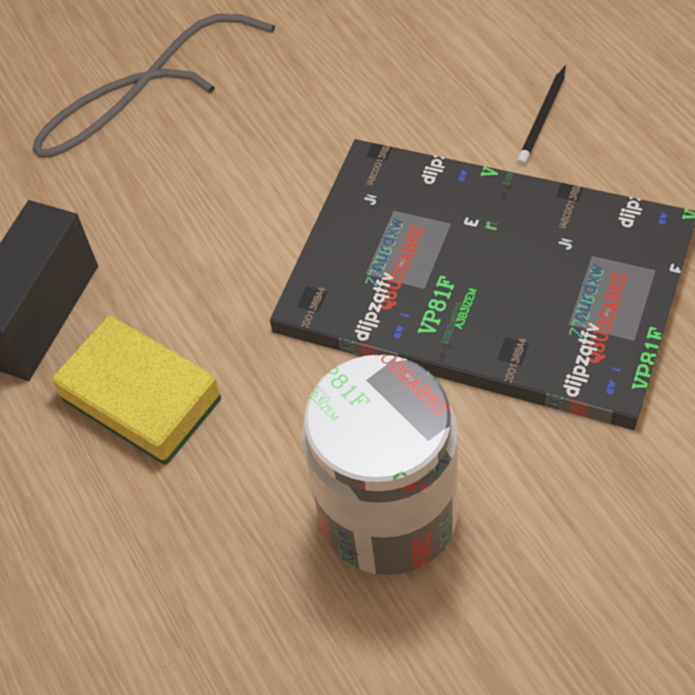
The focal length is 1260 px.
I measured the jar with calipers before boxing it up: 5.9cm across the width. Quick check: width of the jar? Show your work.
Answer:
True size: about 5.9 cm (as stated)
There's nothing to calculate: the width is 5.9 cm.
